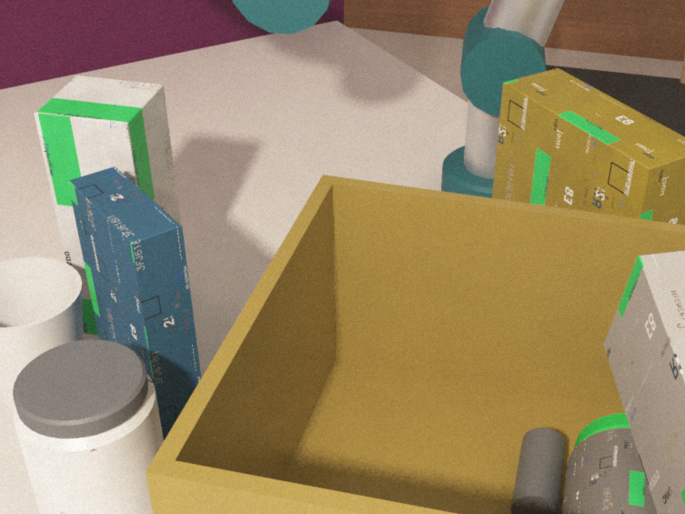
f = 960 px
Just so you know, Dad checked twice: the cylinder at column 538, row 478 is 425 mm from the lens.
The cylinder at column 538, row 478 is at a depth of 425 mm.
